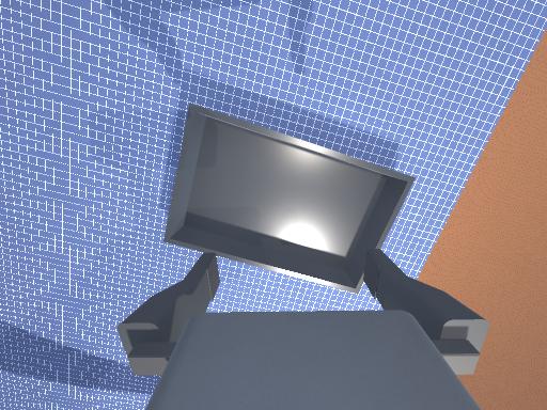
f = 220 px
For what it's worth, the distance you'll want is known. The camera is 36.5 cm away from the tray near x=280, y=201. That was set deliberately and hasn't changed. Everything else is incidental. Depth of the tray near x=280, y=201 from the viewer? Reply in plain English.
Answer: 36.5 cm.
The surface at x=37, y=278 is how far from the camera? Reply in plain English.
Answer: Depth: 40.5 cm.
